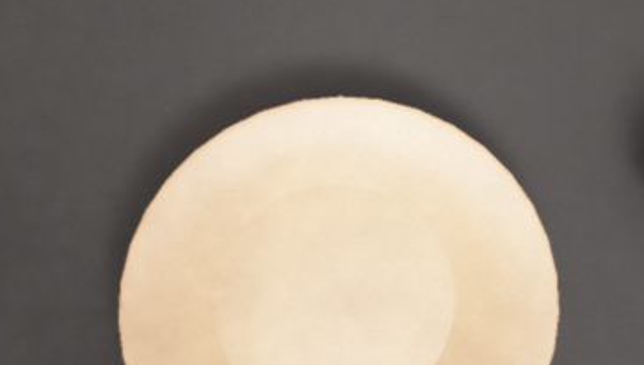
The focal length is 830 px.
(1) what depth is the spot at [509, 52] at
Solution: 41.7 centimeters
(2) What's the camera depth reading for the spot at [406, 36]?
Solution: 40.9 centimeters
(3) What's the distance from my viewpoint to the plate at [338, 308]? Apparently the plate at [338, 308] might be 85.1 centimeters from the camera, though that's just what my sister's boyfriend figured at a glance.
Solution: 43.1 centimeters
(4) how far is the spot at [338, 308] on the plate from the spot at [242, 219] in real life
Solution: 6.7 centimeters
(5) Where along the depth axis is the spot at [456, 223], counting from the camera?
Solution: 42.4 centimeters
